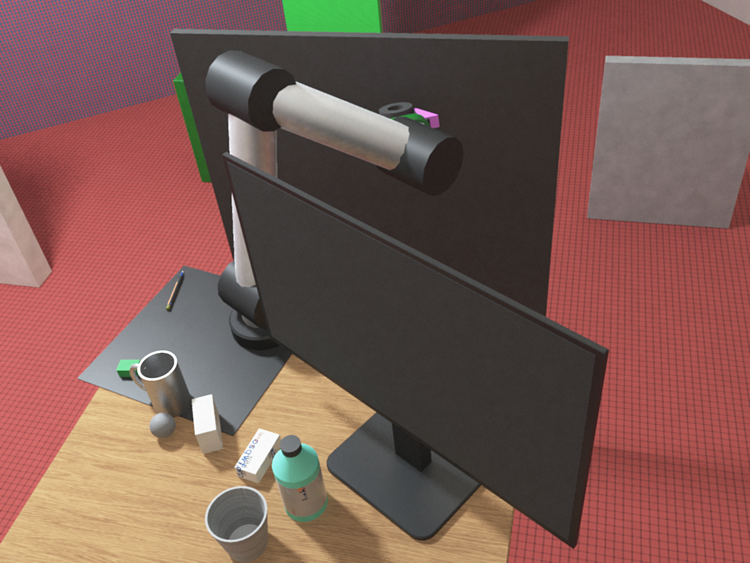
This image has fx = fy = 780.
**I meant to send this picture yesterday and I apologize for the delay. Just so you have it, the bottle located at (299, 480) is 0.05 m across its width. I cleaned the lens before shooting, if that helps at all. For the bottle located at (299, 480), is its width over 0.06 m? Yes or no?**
no

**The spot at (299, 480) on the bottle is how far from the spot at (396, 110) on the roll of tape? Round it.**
0.56 m

